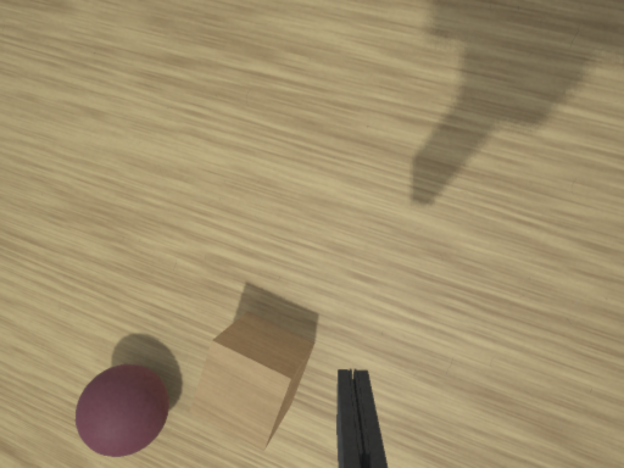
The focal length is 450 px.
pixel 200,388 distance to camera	25cm
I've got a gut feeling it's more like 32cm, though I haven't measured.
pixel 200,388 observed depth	25cm
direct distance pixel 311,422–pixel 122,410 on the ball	12cm
